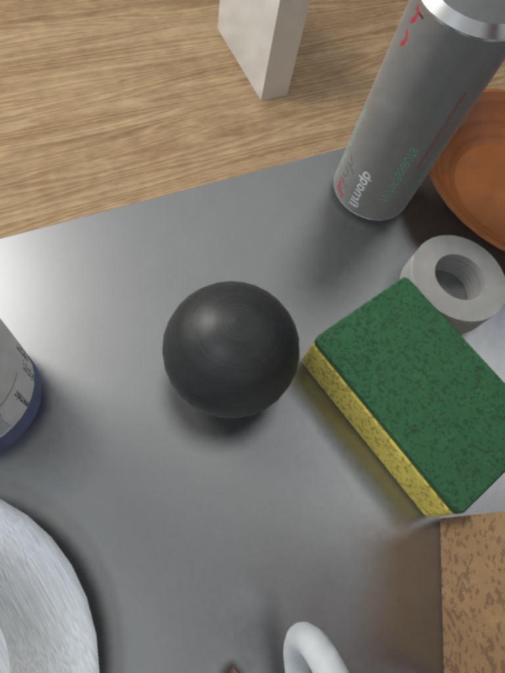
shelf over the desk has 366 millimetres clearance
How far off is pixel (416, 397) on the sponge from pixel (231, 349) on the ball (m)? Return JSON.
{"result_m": 0.101}

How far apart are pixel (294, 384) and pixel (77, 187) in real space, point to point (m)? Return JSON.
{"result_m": 1.322}

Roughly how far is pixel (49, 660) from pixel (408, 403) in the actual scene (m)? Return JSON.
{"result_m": 0.192}

